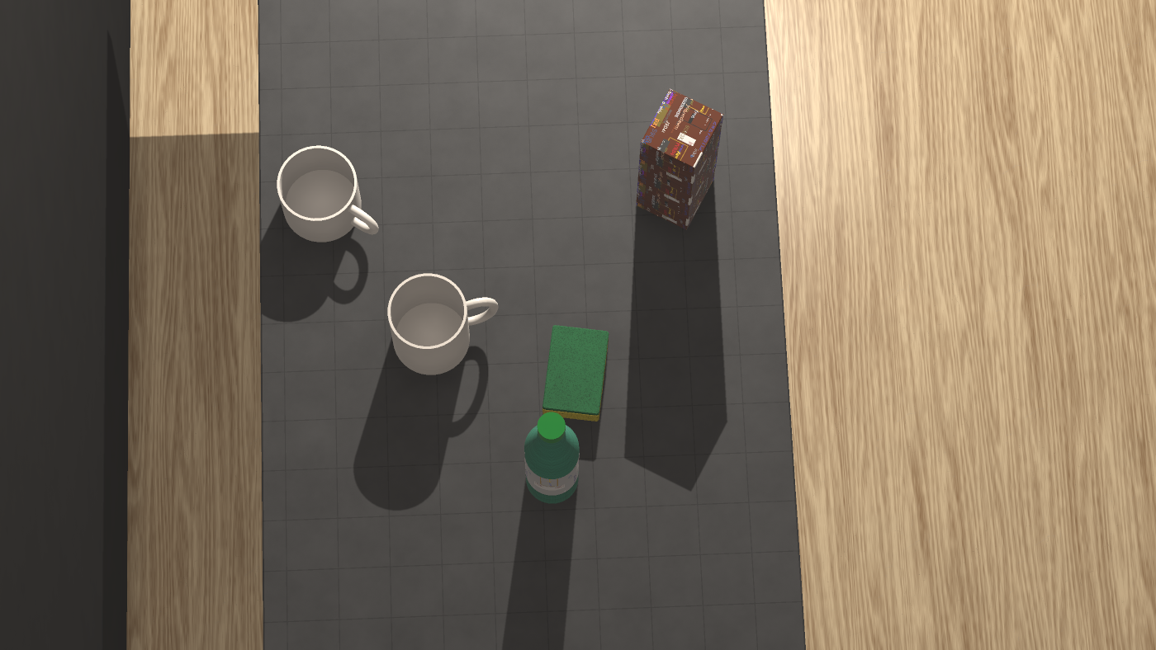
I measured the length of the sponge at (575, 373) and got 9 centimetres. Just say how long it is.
9 centimetres
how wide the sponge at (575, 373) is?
6 centimetres
